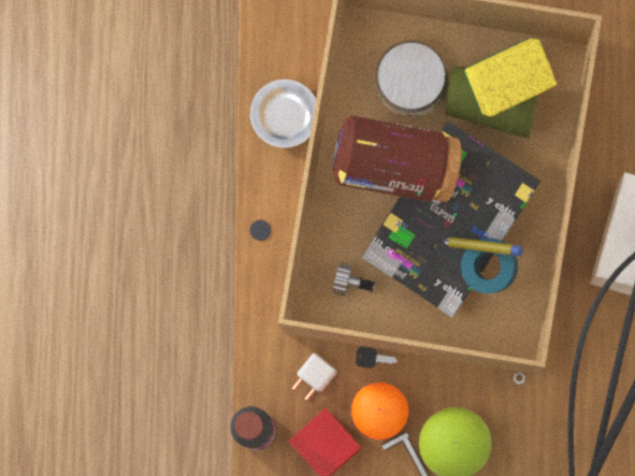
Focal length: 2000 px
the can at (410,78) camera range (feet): 7.6
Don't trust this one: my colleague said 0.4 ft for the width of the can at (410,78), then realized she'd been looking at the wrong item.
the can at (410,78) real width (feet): 0.3
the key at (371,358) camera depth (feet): 7.6
